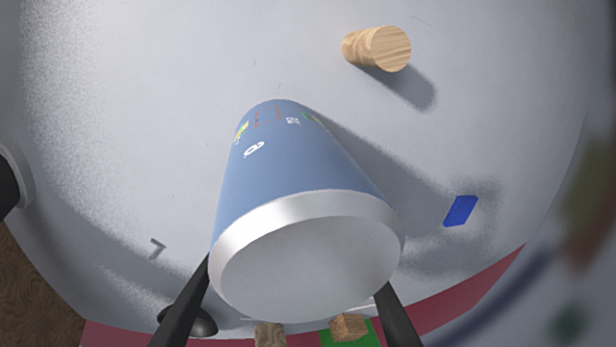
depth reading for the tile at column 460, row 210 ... 0.26 meters
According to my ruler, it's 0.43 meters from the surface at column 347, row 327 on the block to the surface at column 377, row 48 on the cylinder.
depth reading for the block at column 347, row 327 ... 0.35 meters
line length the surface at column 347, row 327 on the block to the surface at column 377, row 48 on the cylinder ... 0.43 meters
